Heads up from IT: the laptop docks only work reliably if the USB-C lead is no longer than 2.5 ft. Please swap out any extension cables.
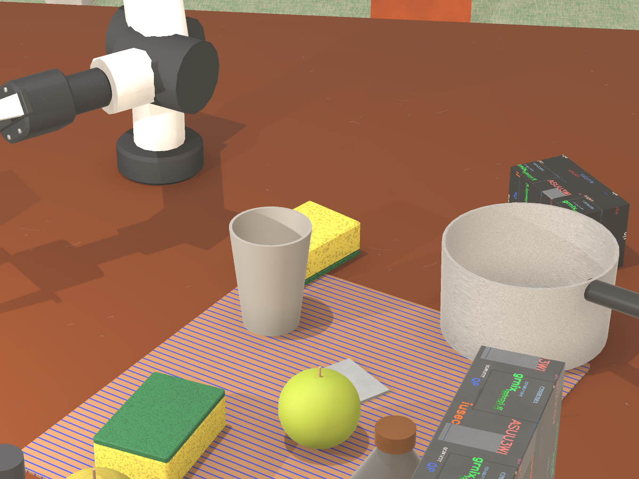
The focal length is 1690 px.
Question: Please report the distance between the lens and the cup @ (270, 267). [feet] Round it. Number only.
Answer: 5

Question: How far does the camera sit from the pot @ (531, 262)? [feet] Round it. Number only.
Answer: 6

